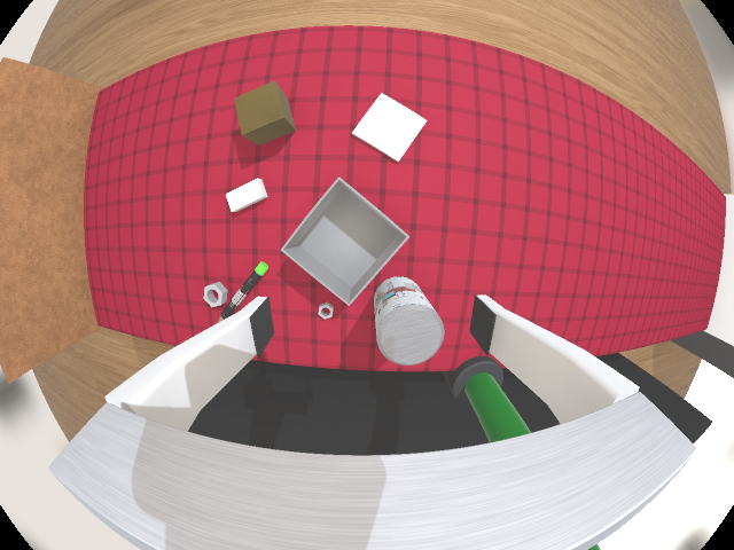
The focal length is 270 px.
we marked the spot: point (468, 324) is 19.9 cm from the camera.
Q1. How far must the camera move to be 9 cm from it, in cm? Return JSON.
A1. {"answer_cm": 10.9}

